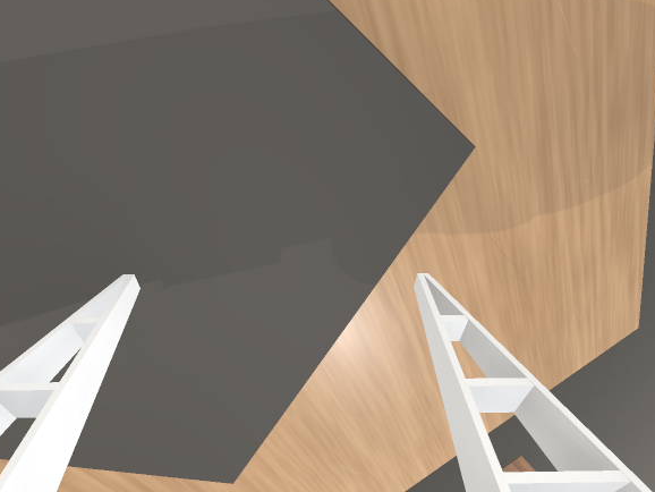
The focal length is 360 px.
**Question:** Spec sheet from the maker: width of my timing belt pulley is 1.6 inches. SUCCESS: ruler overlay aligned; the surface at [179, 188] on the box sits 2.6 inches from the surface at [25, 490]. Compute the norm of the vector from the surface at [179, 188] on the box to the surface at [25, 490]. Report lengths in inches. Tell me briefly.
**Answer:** 2.6 inches

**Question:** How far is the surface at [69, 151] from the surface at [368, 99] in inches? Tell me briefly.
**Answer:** I get 3.1 inches.

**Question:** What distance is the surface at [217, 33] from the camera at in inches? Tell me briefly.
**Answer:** 3.3 inches.

